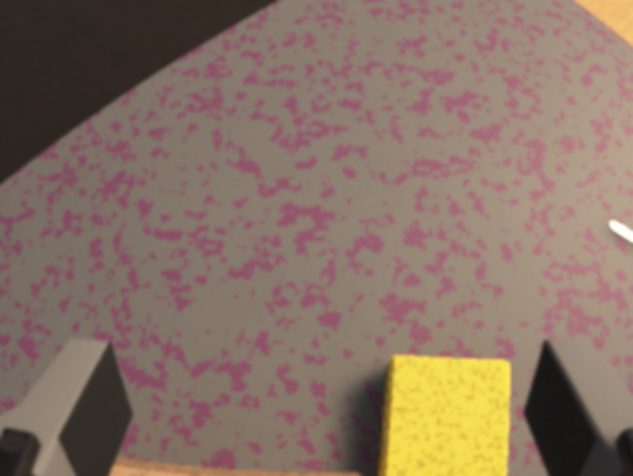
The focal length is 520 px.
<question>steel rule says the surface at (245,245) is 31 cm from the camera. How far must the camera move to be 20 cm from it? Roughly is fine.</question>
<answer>11 cm</answer>
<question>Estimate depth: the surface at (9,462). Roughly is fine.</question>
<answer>7 cm</answer>
